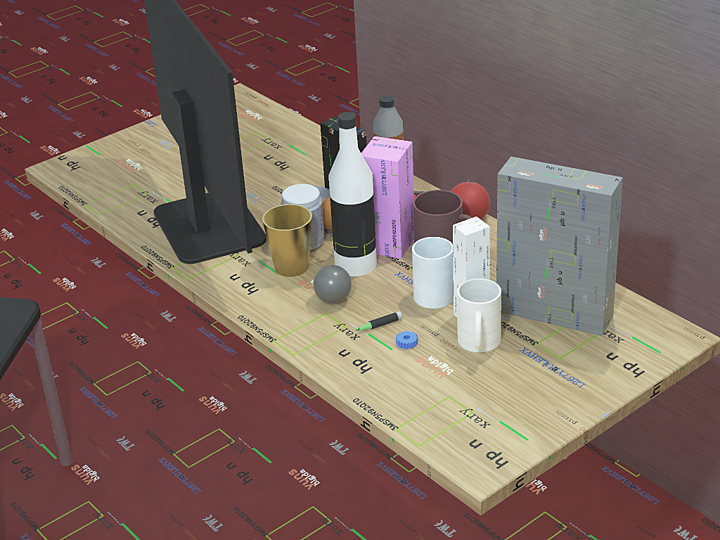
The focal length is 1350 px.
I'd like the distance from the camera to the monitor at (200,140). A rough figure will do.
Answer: The camera sees the monitor at (200,140) at a depth of 8 feet.
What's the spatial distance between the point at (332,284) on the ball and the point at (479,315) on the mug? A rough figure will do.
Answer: The Euclidean distance from the point at (332,284) on the ball to the point at (479,315) on the mug measures 1 foot.
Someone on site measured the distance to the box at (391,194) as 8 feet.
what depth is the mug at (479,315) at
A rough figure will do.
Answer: Along the camera's viewing axis, the mug at (479,315) is 7 feet out.
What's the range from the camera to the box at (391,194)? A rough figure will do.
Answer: Along the camera's viewing axis, the box at (391,194) is 8 feet out.
